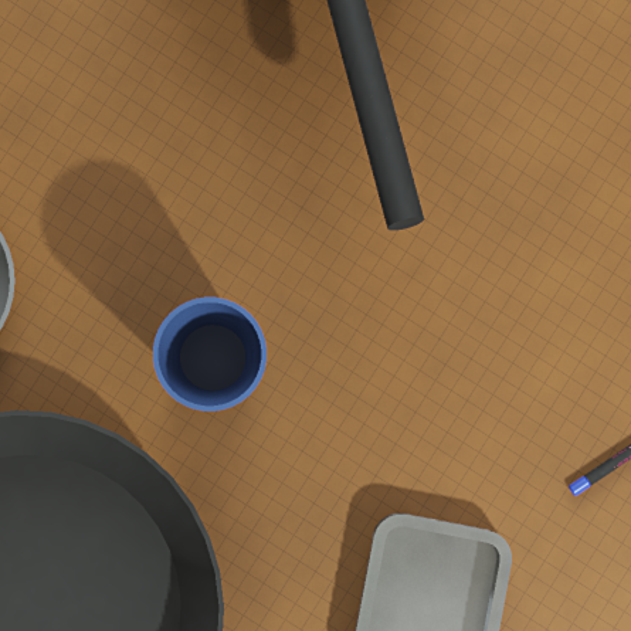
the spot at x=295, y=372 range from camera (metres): 1.54
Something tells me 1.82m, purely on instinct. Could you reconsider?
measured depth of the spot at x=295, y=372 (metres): 1.54
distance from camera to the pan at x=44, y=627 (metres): 1.52
